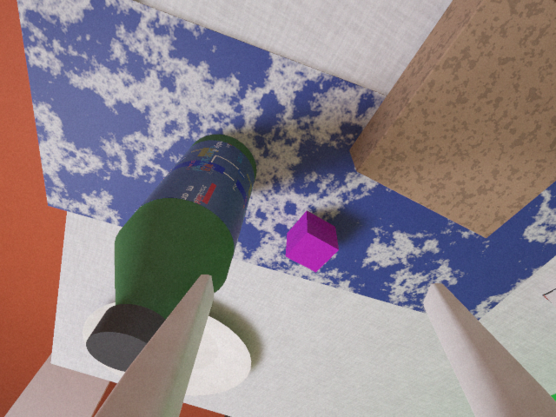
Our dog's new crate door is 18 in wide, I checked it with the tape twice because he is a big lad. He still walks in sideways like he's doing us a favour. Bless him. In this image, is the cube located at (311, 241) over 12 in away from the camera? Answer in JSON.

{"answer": false}

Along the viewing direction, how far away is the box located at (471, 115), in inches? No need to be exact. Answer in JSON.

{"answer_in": 7}

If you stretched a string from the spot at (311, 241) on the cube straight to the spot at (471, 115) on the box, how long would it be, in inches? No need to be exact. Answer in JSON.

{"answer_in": 6}

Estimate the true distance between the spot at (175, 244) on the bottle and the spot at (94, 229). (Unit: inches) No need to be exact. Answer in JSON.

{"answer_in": 9}

